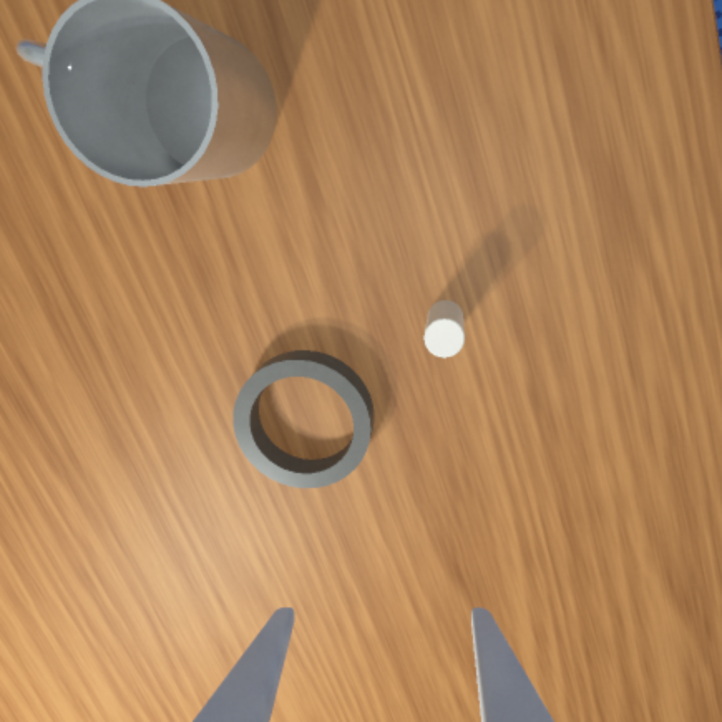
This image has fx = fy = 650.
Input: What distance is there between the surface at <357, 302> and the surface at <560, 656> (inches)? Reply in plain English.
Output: That's roughly 13.6 in.
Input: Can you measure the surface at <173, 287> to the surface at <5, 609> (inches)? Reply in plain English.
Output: ~13.7 in
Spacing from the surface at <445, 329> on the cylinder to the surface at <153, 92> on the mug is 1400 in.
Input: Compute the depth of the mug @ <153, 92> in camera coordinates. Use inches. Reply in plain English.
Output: About 17.1 in.
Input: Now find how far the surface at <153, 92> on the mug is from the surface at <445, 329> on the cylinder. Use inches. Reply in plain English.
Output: 1400 in can't be right. It looks like about 9.5 in.
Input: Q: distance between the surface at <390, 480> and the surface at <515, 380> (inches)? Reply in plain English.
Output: 4.9 in or so.
